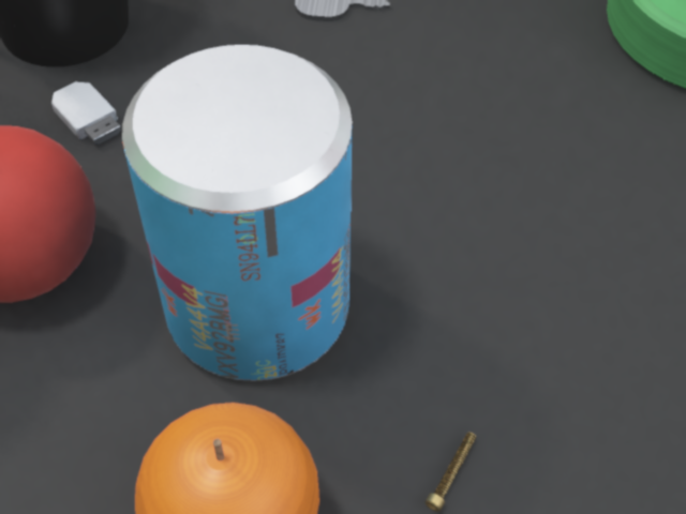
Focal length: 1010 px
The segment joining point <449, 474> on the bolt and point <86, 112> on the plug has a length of 23.7 centimetres.
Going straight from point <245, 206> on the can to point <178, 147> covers 3.1 centimetres.
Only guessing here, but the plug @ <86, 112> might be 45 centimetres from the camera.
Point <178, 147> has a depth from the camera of 31.5 centimetres.
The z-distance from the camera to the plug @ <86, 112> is 46.7 centimetres.
